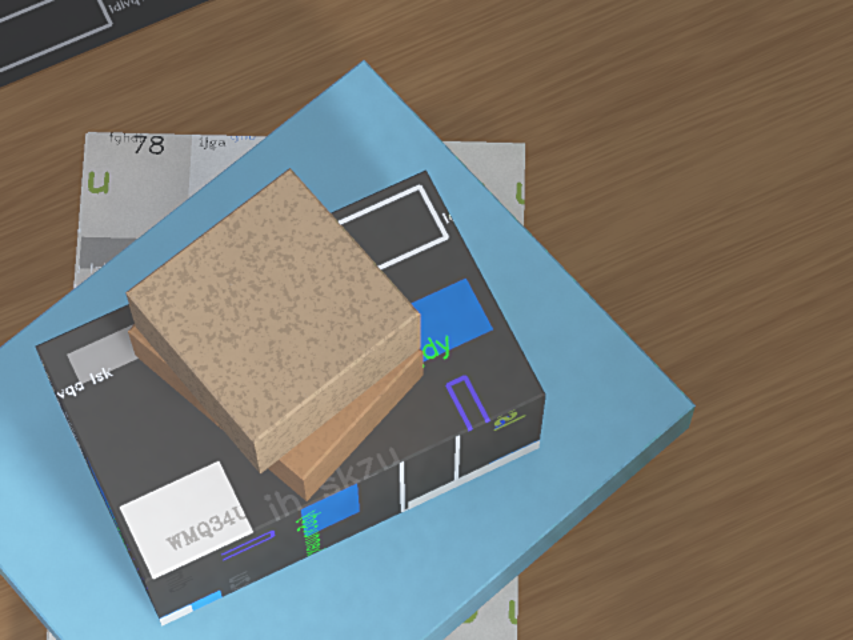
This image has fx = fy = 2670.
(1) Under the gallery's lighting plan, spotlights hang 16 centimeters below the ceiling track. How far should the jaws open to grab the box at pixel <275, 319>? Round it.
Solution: ~7 centimeters.
